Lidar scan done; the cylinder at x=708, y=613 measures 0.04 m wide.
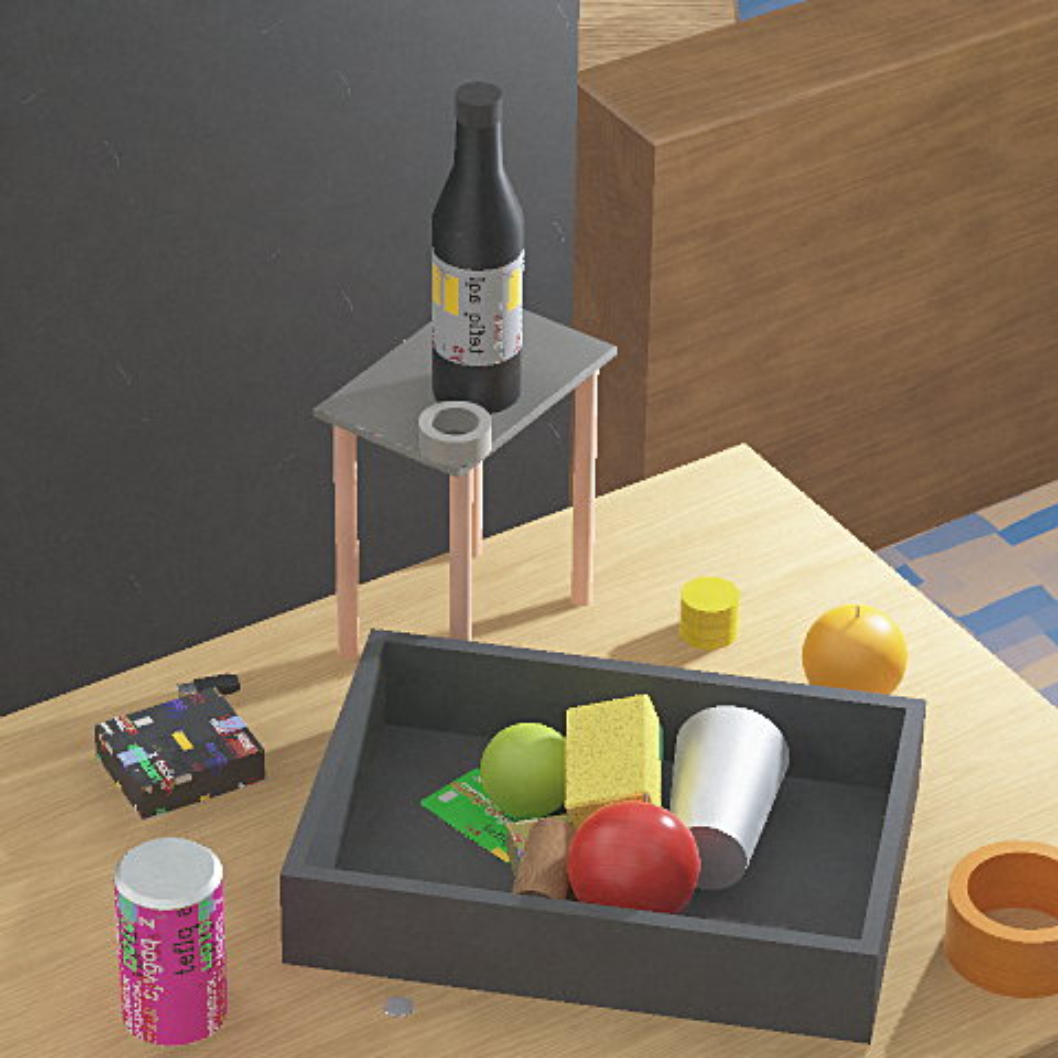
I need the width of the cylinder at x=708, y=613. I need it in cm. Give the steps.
Real span = 4.0 cm (given)
Answer: 4.0 cm
